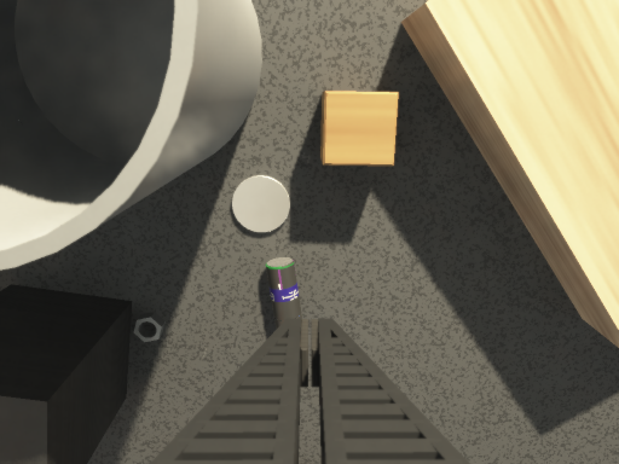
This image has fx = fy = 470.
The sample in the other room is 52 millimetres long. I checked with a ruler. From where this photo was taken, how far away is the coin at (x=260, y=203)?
~169 millimetres

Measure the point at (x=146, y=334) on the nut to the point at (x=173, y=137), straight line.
~132 millimetres

